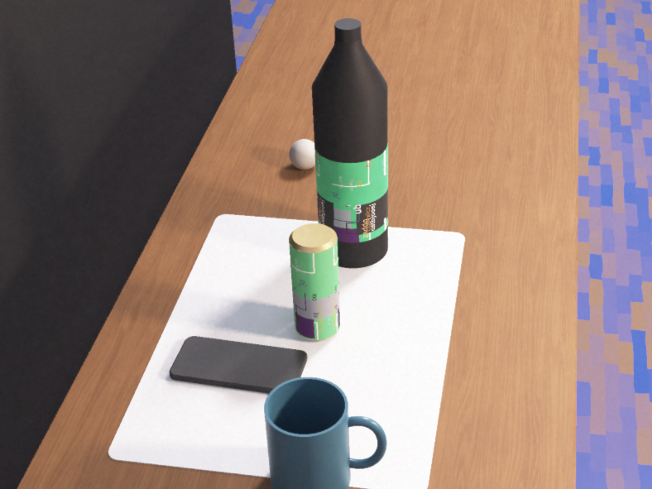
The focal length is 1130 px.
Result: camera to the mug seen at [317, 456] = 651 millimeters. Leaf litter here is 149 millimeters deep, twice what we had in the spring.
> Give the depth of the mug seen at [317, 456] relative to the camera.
651 millimeters
